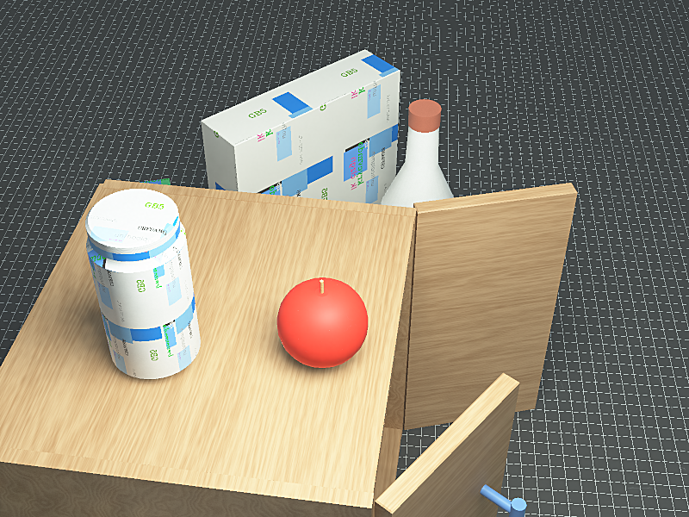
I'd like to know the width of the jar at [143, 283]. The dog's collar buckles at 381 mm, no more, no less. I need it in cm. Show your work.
Depth ≈ 64.6 cm
Endpoints: (95, 290), (191, 277)
Apparent size = √((191 - 95)² + (290 - 277)²) = 97 px
Focal length ≈ 1000 px
Real size = depth · apparent size / focal length = 64.6 · 97 / 1000 = 6.3 cm
